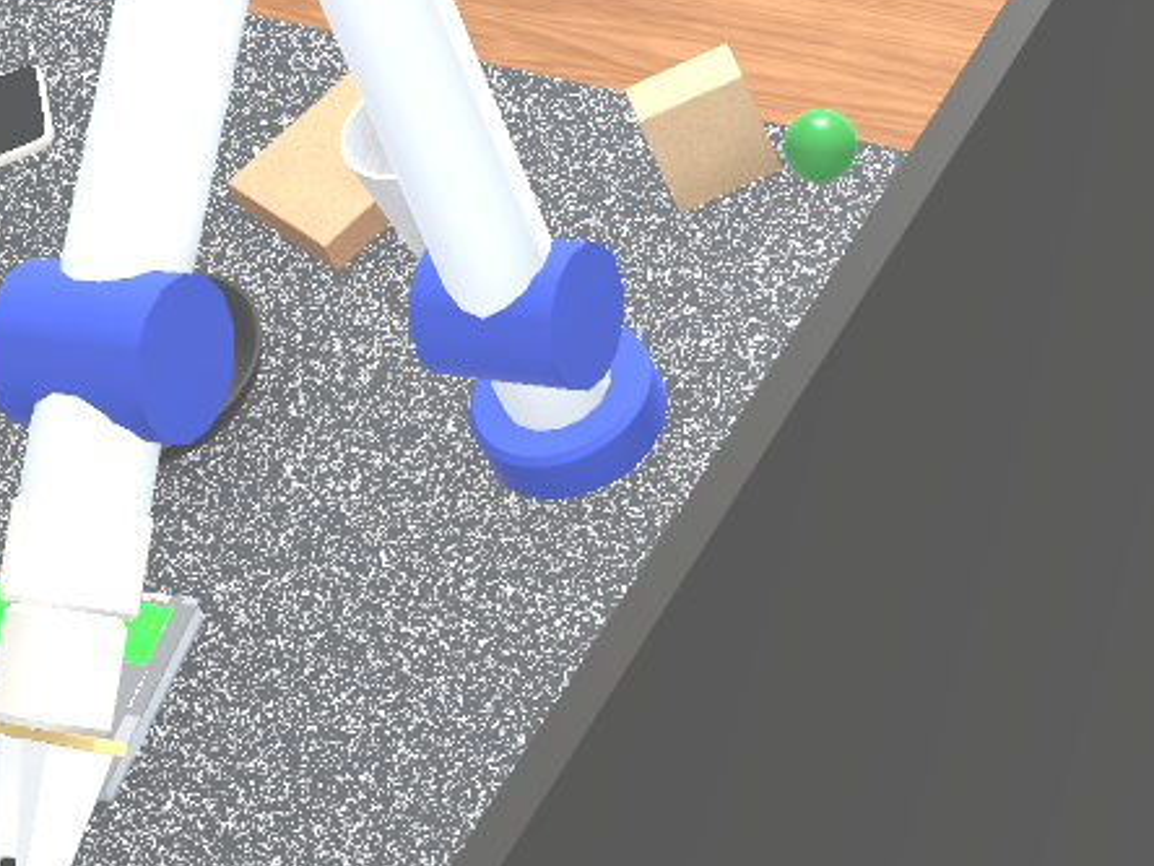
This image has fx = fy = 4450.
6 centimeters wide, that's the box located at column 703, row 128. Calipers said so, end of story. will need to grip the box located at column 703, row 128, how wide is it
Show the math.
Physical size = 6.0 cm (given)
No estimate is needed, so the answer is 6.0 cm.
